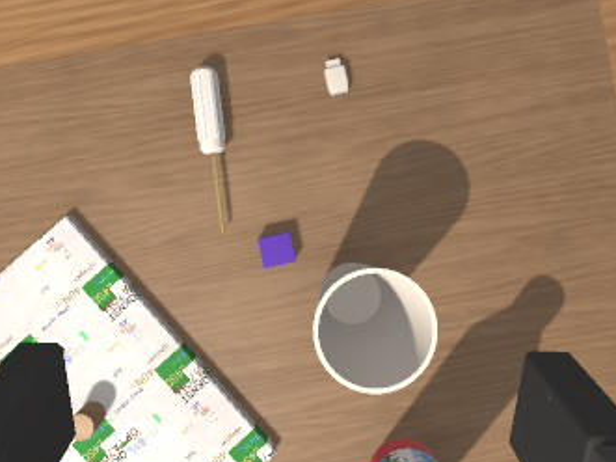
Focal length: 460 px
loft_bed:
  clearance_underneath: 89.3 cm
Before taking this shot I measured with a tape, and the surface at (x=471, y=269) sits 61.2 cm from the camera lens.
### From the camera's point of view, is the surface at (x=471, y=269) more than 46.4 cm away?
Yep

